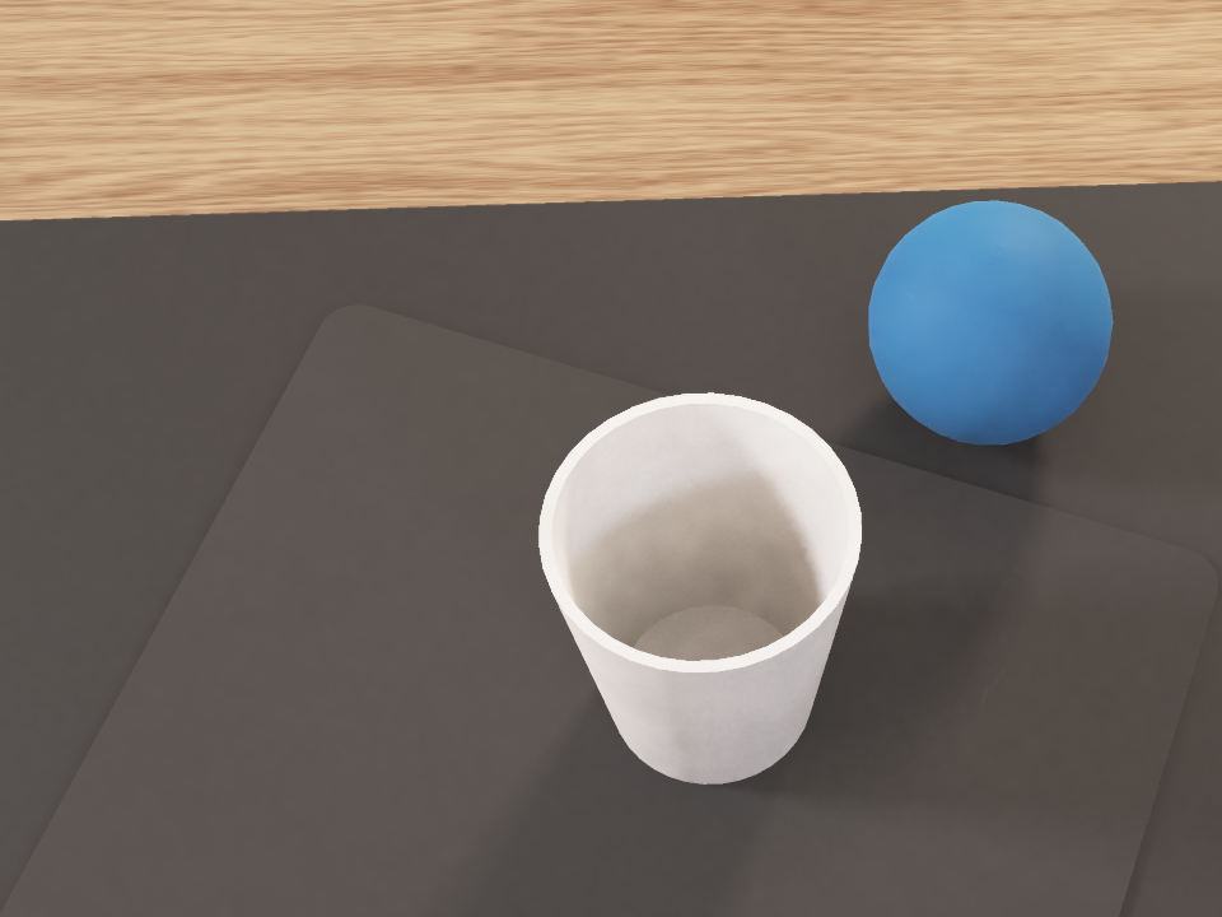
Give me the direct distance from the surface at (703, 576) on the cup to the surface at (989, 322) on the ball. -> 10.1cm
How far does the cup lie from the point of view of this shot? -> 68.8cm
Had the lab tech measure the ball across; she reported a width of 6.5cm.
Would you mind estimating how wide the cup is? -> 7.4cm
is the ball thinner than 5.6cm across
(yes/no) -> No
